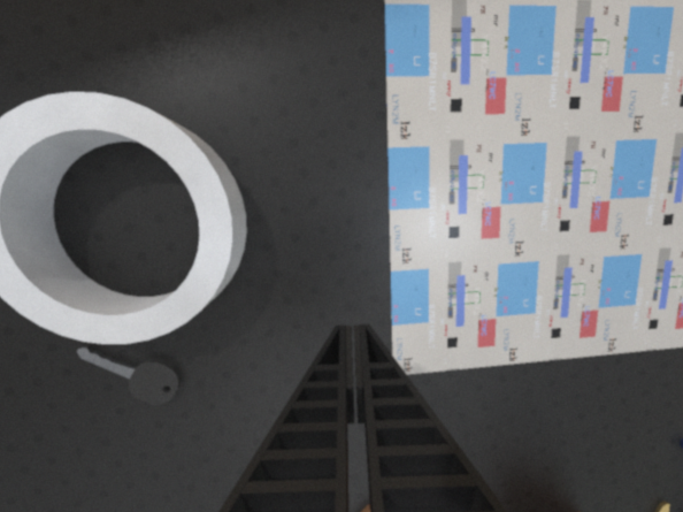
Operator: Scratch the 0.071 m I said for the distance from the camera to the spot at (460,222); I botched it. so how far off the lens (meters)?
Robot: Approximately 0.156 m.
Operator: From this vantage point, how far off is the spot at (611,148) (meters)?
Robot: Approximately 0.154 m.
